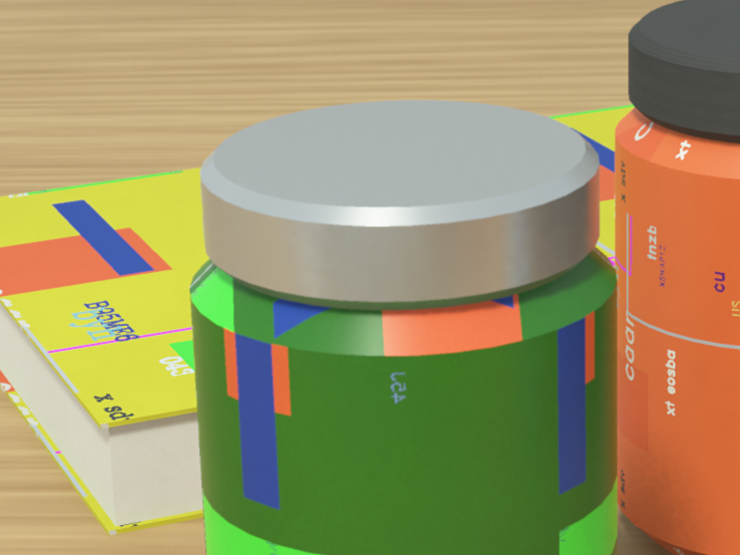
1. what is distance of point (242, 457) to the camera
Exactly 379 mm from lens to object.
379 mm
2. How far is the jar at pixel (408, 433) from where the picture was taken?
Roughly 366 mm
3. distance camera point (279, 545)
Roughly 379 mm
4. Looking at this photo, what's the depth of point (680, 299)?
Roughly 464 mm
